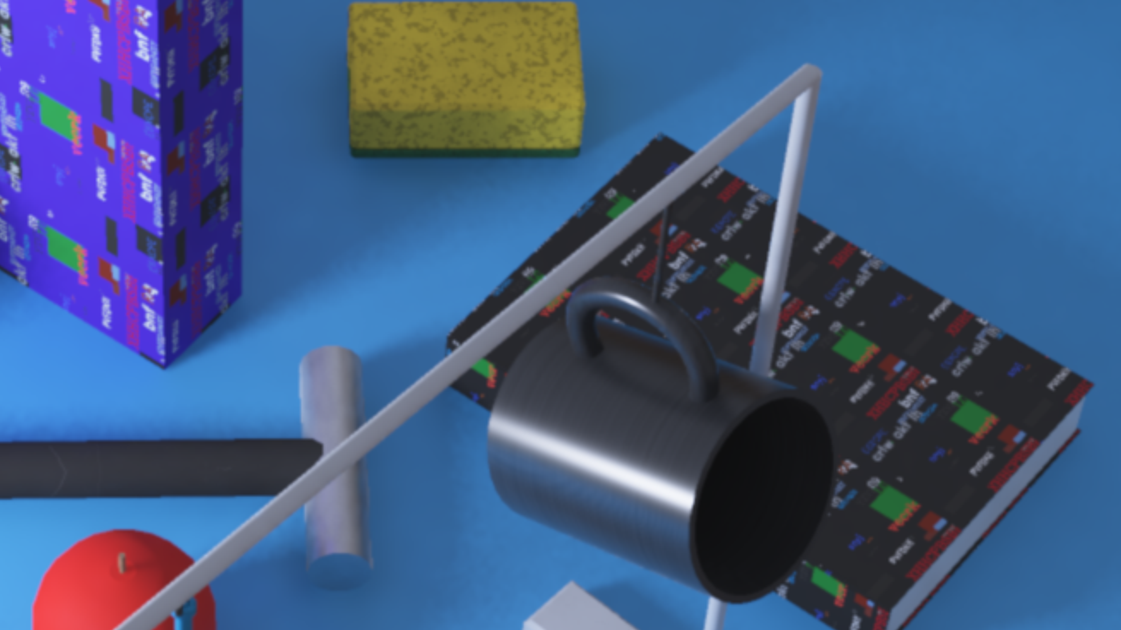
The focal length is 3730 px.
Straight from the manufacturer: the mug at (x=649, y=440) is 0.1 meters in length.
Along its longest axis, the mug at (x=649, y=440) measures 0.1 meters.
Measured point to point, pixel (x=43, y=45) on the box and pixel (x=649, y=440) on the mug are 0.33 meters apart.
